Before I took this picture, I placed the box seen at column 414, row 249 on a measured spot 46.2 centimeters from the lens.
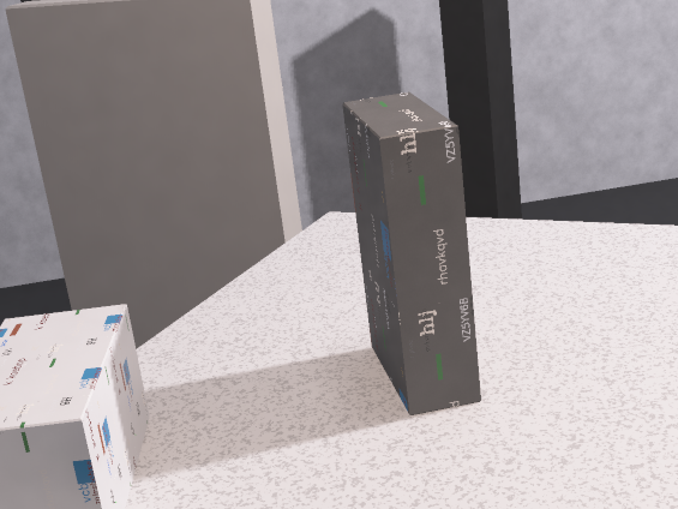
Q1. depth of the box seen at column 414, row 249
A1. 46.2 centimeters.

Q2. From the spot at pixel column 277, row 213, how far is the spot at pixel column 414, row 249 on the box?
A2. 89.9 centimeters.

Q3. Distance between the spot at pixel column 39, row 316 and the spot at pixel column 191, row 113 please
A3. 89 centimeters.

